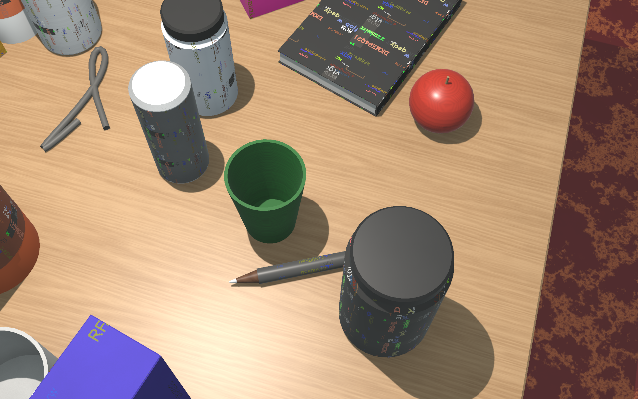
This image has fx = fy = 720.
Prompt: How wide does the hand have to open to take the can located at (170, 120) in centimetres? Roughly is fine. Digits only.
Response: 5

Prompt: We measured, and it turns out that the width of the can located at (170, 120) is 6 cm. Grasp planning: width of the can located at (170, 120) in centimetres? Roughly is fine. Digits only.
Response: 6

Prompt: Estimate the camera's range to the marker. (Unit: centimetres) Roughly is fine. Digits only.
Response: 77

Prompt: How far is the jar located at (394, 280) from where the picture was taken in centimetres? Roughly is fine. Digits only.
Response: 60

